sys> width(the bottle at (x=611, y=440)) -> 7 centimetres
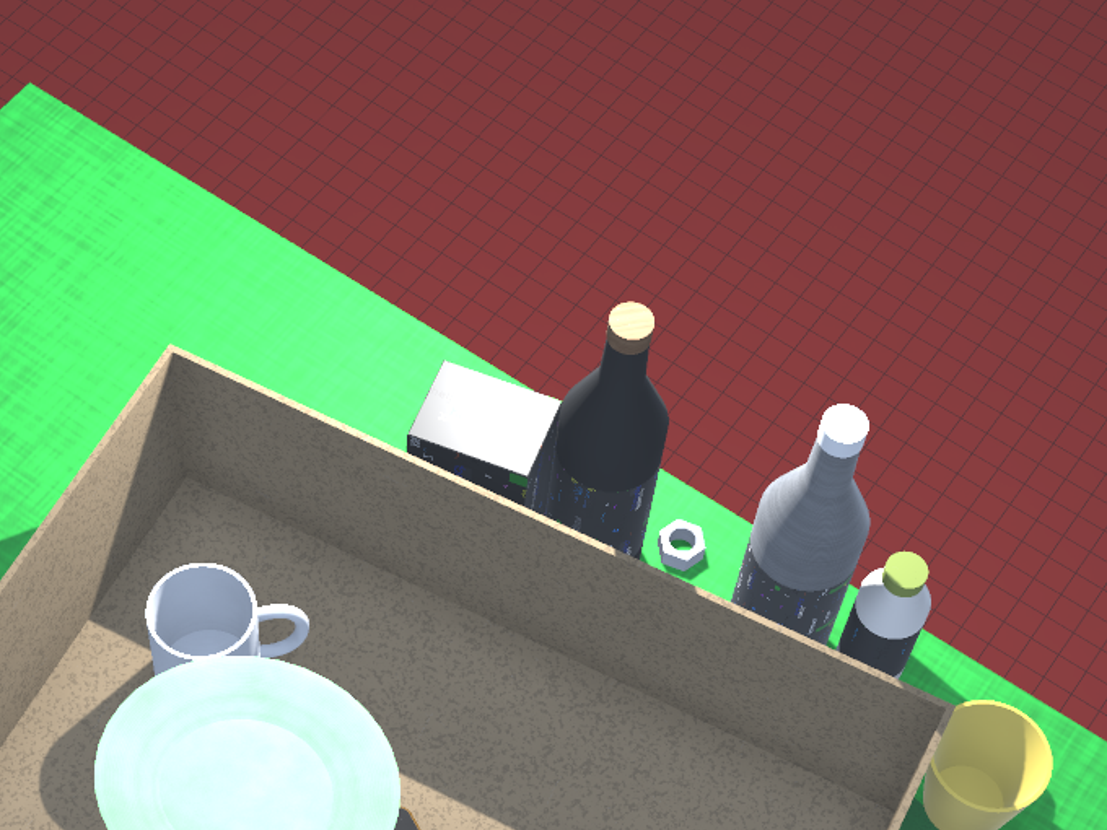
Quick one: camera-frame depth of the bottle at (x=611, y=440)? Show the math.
Actual size = 7.0 cm (as stated)
Edges: (560, 415), (664, 436)
Apparent size = √((664 - 560)² + (436 - 415)²) = 106 px
Focal length ≈ 2360 px
Depth = focal length × actual size / apparent size = 2360 × 7.0 / 106 = 155.8 cm
